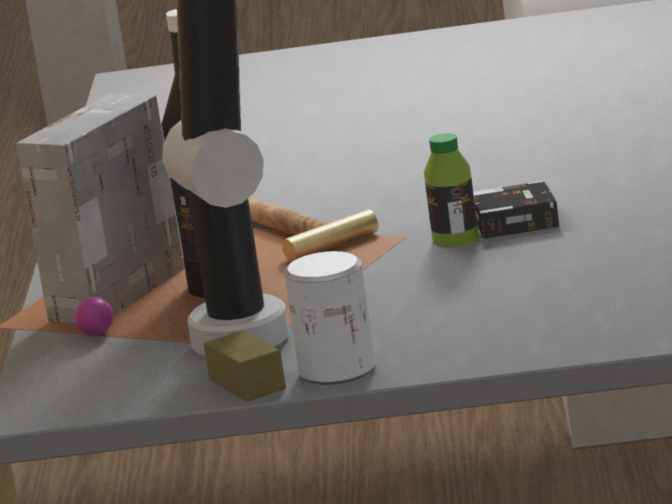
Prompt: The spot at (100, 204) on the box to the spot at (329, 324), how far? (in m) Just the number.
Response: 0.37

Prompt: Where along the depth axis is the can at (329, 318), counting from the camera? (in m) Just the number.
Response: 2.49

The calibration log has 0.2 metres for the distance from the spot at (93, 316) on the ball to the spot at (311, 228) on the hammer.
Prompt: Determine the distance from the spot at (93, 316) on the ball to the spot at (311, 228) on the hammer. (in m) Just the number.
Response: 0.2

